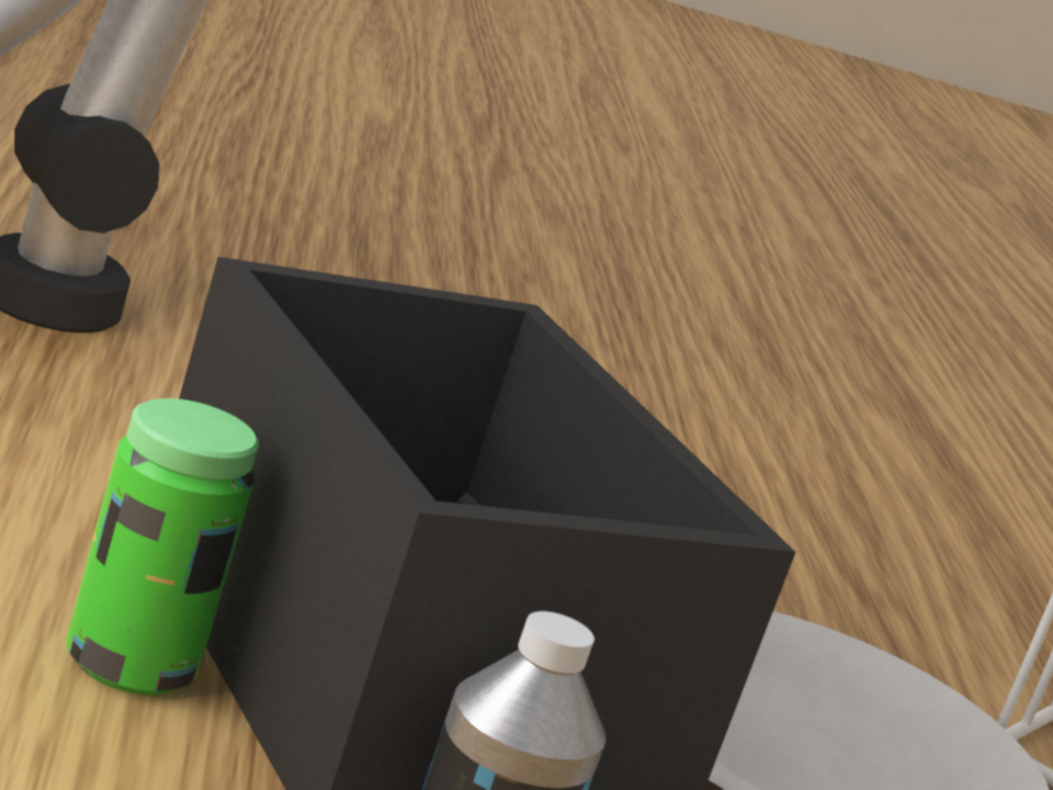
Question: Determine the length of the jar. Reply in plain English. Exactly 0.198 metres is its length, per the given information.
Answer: The span of the jar along its longest direction is 0.198 metres.

